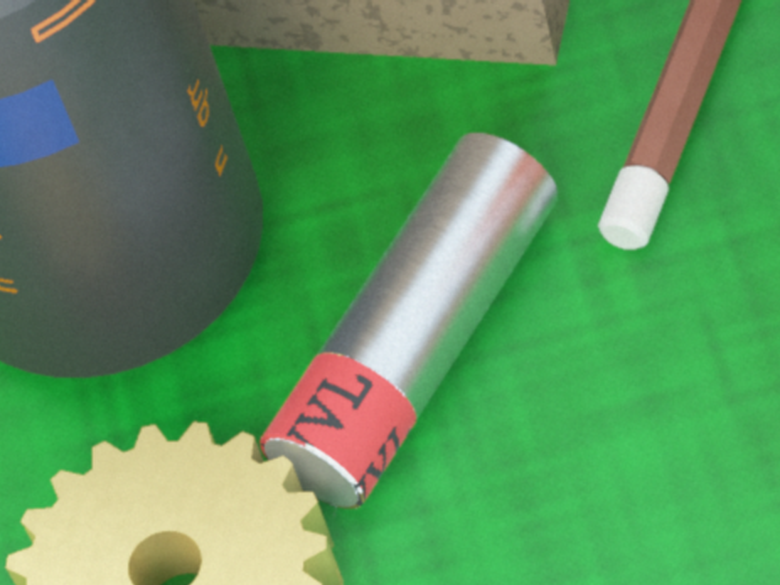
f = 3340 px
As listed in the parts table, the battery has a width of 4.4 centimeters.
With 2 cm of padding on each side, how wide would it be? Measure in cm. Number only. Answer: 8.4
